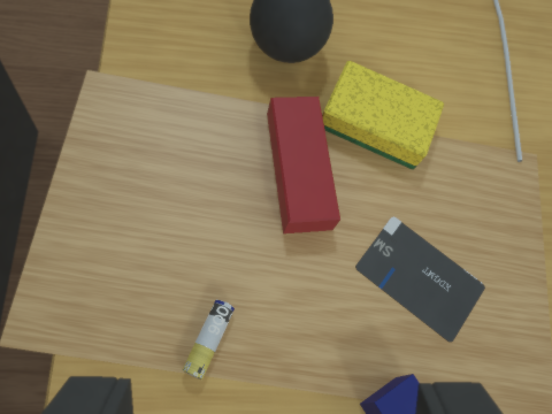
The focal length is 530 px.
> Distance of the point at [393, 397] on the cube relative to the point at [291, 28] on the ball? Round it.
27 cm
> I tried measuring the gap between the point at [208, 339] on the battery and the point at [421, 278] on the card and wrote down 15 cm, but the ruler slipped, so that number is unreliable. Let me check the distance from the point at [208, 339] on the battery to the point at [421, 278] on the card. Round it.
16 cm
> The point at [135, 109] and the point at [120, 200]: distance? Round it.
8 cm
